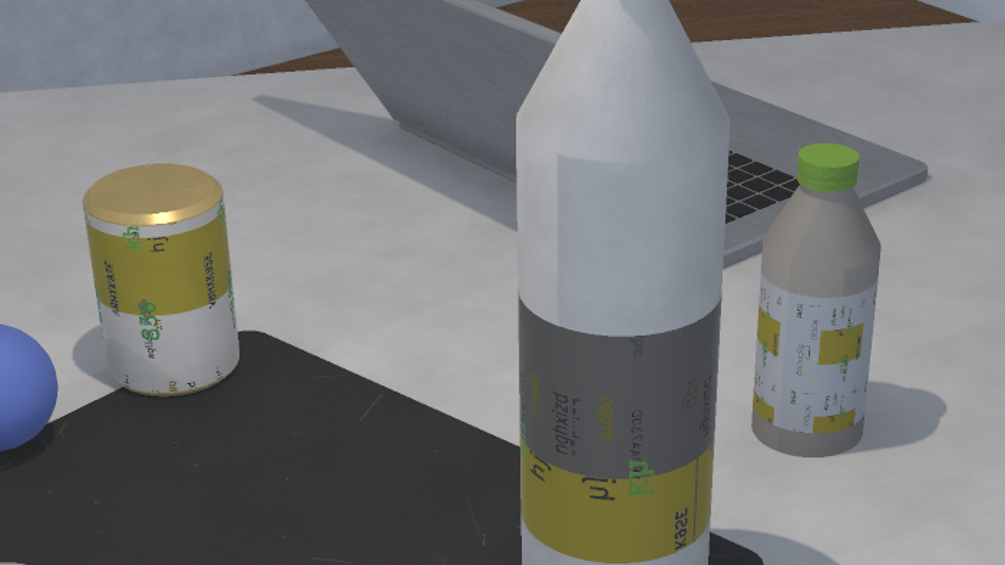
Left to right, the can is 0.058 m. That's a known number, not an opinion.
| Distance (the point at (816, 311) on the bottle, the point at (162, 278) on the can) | 0.277 m |
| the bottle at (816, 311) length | 0.132 m |
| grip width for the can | 0.058 m |
